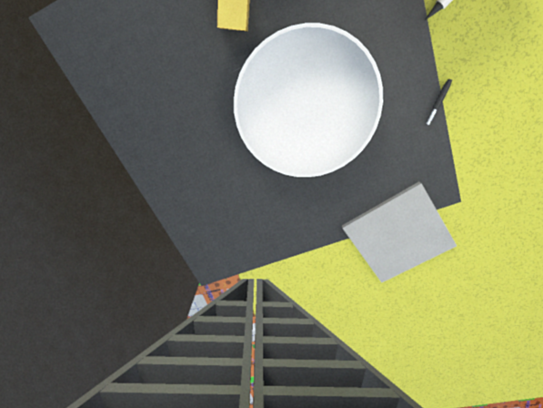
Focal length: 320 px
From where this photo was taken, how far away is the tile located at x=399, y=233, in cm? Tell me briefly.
About 42.4 centimetres from the camera.

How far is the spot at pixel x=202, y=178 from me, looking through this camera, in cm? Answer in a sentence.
That's 40.4 centimetres.

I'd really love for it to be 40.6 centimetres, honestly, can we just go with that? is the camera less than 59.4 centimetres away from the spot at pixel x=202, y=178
Yes.

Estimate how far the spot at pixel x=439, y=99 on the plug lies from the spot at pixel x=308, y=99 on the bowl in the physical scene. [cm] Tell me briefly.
Around 14.1 centimetres.

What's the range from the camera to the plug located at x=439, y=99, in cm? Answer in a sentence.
Its depth is about 35 centimetres.

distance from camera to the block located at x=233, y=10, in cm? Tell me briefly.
30.5 centimetres, roughly.

